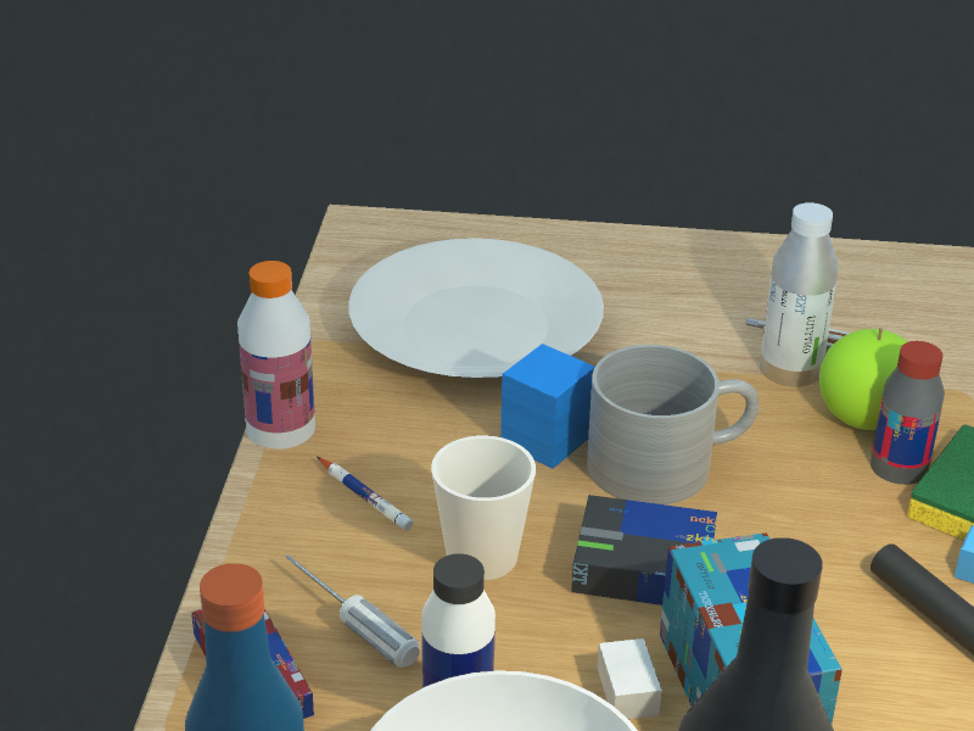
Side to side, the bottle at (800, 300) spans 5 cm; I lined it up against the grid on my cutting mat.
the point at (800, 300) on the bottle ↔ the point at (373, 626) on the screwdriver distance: 44 cm.
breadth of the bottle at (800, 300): 5 cm.
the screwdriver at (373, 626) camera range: 111 cm.
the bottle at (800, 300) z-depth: 133 cm.
